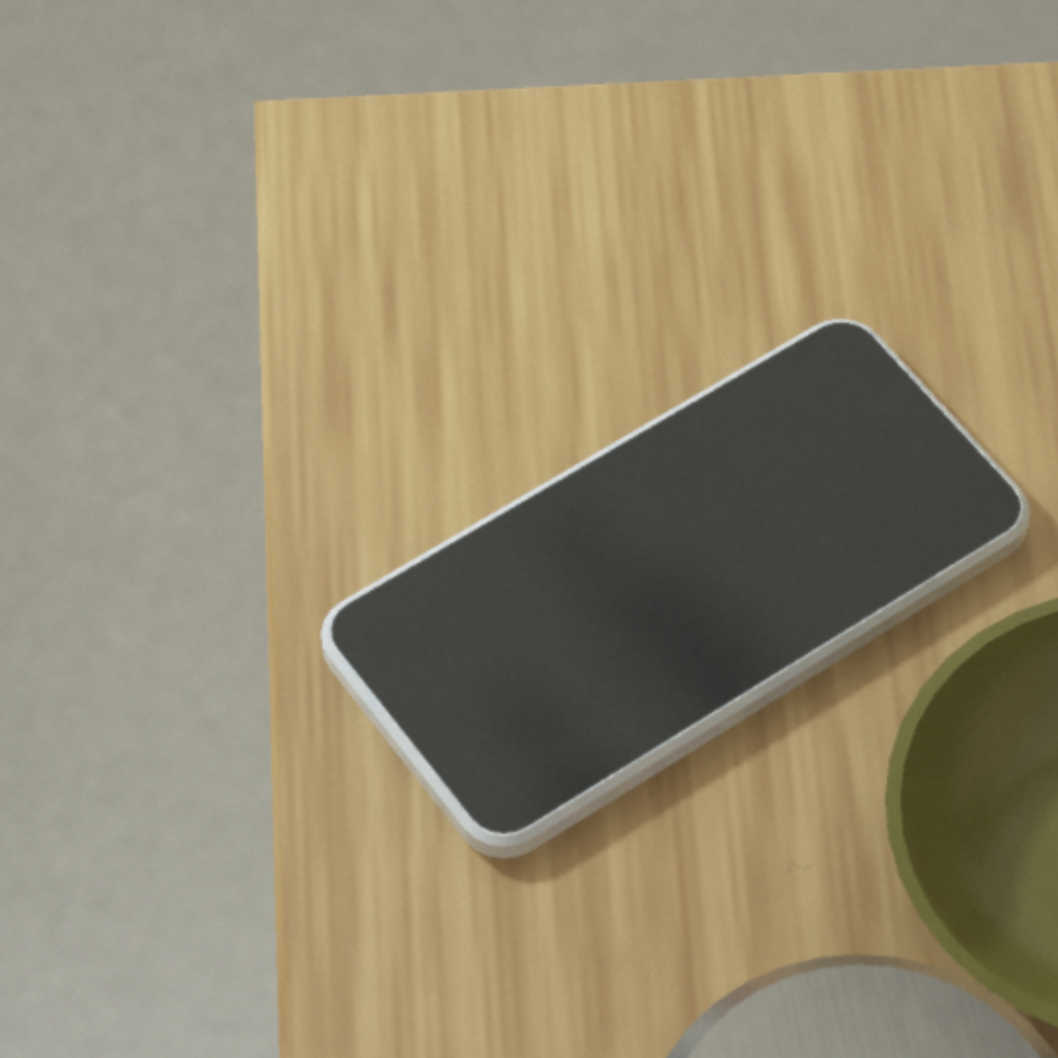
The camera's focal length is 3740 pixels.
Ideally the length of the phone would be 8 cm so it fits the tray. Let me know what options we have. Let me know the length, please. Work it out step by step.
Distance from the camera ≈ 78.0 cm
Edge pixels: (395, 751), (947, 410)
Apparent size = sqrt((947 - 395)^2 + (751 - 410)^2) = 649 px
True size = distance from the camera * apparent size / focal length = 78.0 * 649 / 3740 = 13.5 cm
